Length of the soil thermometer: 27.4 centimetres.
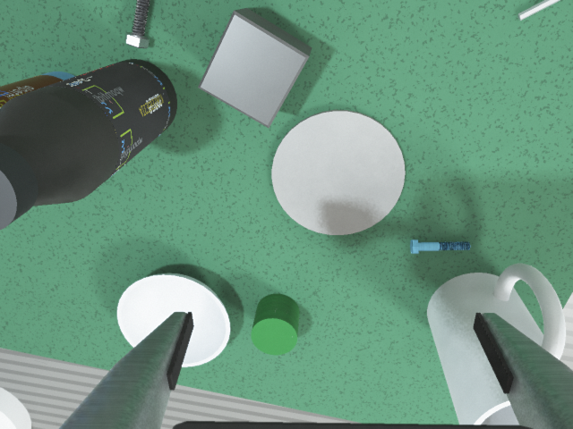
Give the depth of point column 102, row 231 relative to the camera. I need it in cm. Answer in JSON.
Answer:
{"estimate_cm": 34.4}
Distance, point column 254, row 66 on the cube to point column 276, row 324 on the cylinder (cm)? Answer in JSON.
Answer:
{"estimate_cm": 17.9}
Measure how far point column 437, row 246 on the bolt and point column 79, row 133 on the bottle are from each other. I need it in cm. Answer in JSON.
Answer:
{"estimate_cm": 23.4}
